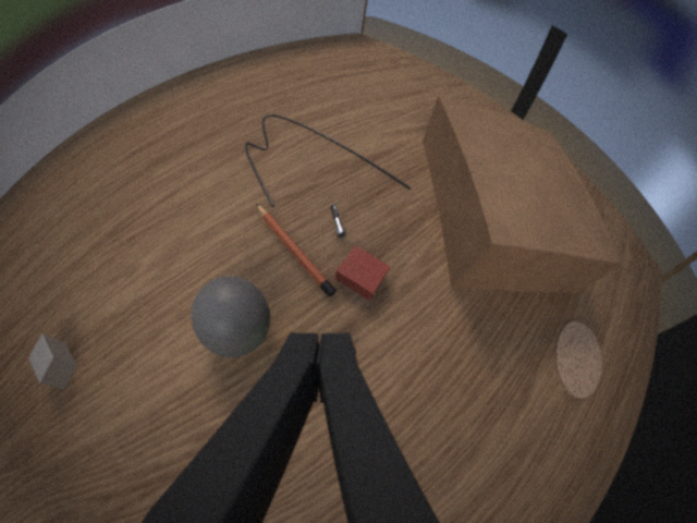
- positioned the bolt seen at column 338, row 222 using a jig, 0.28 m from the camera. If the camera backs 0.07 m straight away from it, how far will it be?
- That comes to 0.35 m.
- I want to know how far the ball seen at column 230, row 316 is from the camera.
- That's 0.17 m.
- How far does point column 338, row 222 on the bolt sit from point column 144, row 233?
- It comes to 0.229 m.
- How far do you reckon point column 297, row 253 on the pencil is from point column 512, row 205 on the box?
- Straight line: 0.206 m.
